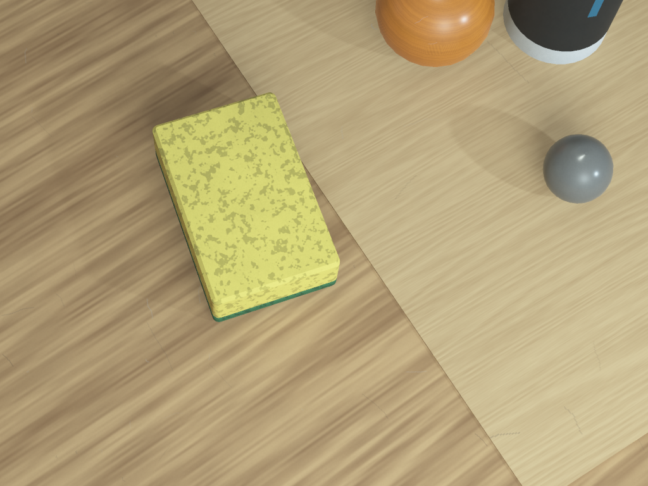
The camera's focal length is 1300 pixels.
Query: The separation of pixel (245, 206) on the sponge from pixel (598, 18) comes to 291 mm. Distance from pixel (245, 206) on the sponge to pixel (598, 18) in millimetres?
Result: 291 mm
